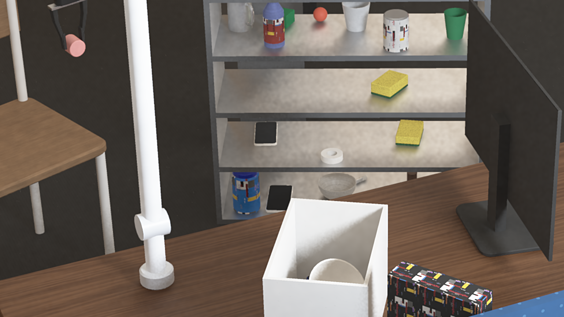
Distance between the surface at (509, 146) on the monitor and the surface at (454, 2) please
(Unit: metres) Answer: 2.91m
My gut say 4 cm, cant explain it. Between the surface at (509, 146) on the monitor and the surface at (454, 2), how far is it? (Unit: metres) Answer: 2.91m
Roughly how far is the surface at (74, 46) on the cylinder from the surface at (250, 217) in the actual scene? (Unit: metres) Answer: 1.39m
